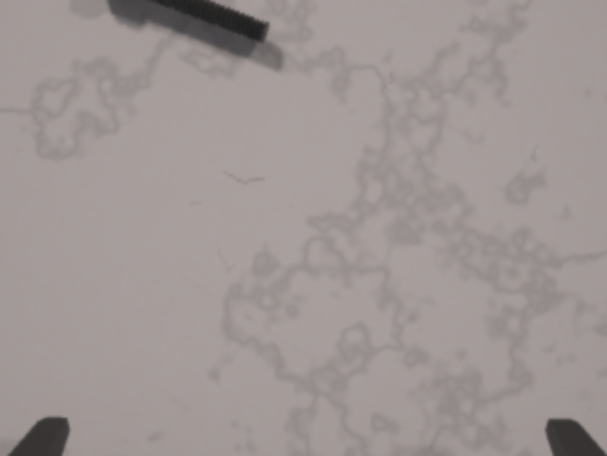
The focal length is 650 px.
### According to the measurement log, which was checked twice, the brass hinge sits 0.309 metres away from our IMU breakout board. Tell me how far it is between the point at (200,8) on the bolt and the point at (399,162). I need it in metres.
0.055

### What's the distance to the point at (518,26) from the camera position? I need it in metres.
0.15

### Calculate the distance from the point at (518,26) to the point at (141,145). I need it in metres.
0.089

